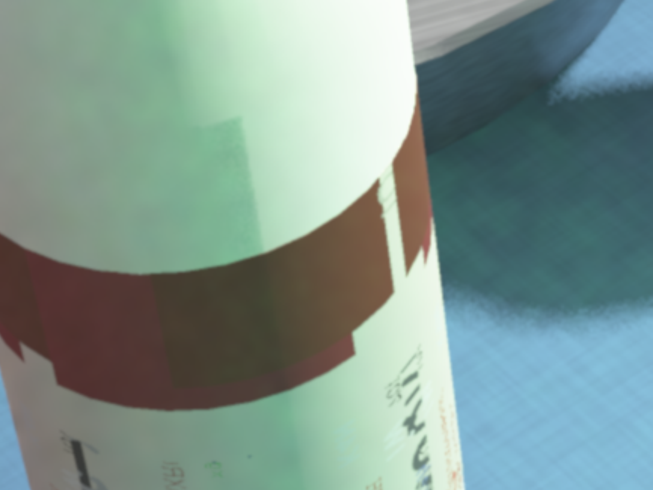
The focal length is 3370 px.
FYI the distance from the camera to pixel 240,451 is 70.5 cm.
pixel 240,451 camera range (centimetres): 70.5
